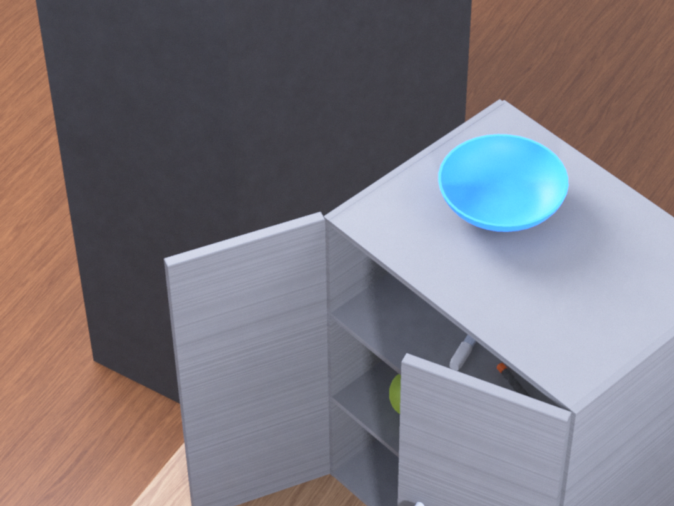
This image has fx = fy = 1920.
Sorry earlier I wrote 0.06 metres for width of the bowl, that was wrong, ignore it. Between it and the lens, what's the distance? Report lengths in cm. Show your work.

True size ≈ 15.0 cm
Endpoints: (439, 182), (567, 182)
Size in the image = 567 - 439 = 128 px
Depth = focal length × true size / size in the image = 1920 × 15.0 / 128 = 225.0 cm
